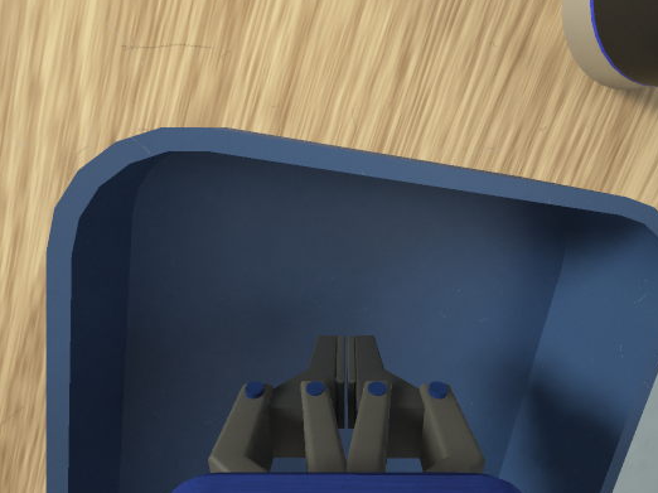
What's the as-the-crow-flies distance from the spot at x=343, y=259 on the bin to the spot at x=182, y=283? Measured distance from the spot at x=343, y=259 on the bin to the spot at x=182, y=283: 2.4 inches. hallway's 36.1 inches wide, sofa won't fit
2.4 inches
